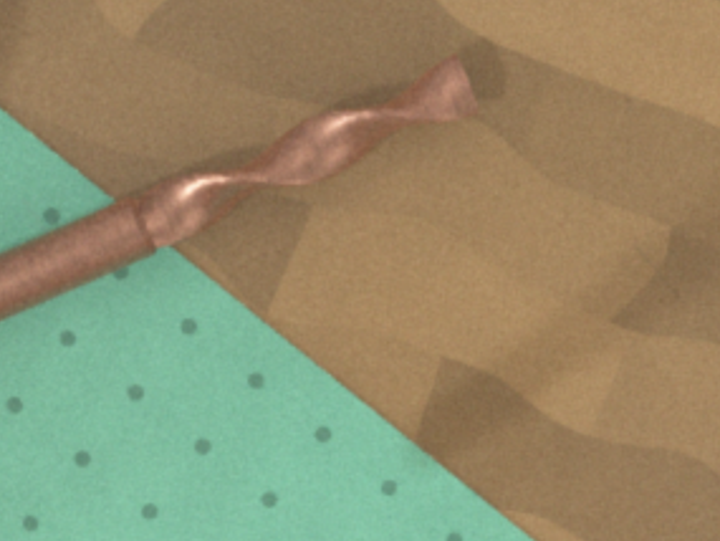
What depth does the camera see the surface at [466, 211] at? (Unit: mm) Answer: About 203 millimeters.
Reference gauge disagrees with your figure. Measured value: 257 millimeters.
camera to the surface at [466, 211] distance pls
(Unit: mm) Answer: 257 millimeters.
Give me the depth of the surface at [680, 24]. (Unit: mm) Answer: About 256 millimeters.
